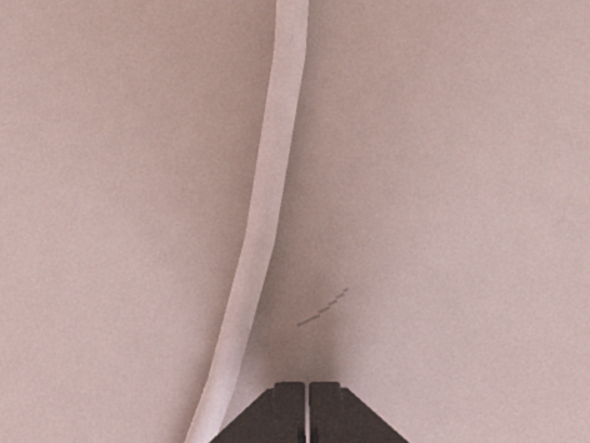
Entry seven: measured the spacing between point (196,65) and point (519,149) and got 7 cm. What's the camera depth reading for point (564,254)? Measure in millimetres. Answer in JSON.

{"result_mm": 120}

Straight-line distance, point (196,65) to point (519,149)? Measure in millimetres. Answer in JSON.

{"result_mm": 70}

